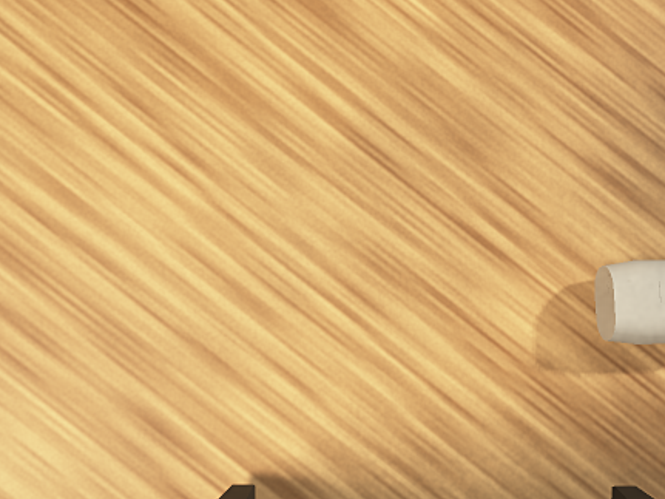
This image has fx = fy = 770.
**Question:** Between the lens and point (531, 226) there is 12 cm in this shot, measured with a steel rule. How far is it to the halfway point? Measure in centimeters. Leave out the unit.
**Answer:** 6

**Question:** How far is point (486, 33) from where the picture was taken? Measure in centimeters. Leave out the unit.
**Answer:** 12.4

